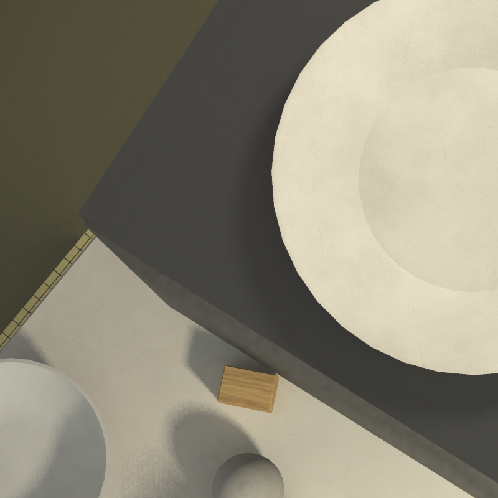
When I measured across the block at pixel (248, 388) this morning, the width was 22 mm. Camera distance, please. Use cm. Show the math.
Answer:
Physical span = 2.2 cm (given)
Edge pixels: (244, 407), (252, 369)
Span in the image = √((252 - 244)² + (407 - 369)²) = 39 px
Focal length ≈ 1830 px
Distance = focal length × physical span / span in the image = 1830 × 2.2 / 39 = 103.2 cm
